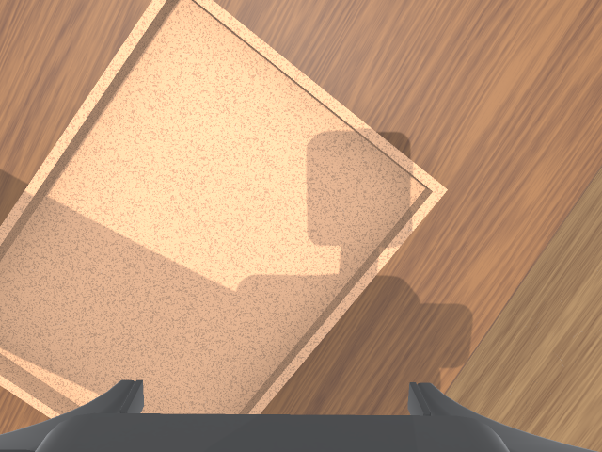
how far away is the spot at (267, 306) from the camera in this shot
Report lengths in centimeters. 26.1 cm from the camera.
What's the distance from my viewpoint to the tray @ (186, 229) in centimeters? That's 25.2 cm.
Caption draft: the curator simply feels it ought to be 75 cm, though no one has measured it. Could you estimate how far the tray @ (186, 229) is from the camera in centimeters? Its depth is about 25.2 cm.
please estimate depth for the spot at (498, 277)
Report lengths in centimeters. Estimated at 26.2 cm.
